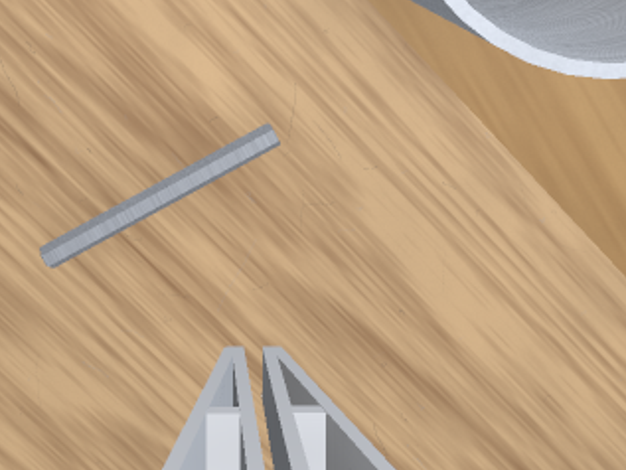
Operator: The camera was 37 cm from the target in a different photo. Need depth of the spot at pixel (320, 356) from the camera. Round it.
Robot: 28 cm.
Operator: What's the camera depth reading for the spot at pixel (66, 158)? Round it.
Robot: 25 cm.
